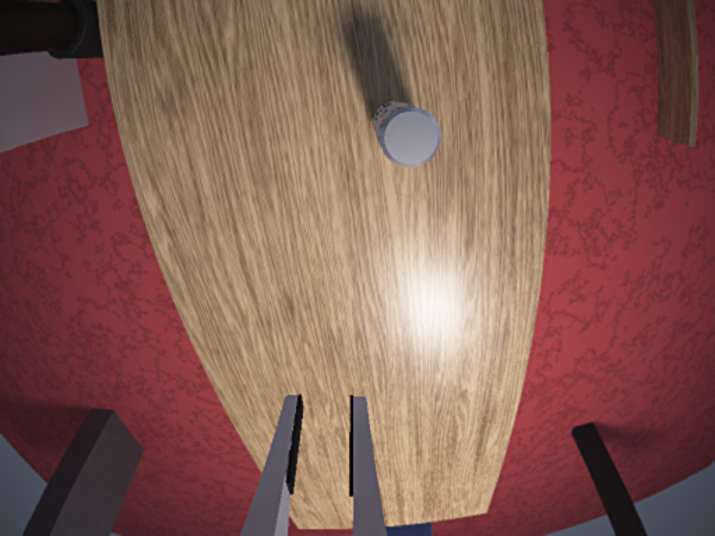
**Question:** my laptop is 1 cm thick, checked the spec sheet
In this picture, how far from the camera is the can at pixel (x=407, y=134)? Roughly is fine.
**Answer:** 29 cm

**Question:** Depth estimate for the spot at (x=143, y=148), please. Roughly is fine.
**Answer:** 42 cm

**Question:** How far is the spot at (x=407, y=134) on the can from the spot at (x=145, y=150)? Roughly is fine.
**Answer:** 35 cm

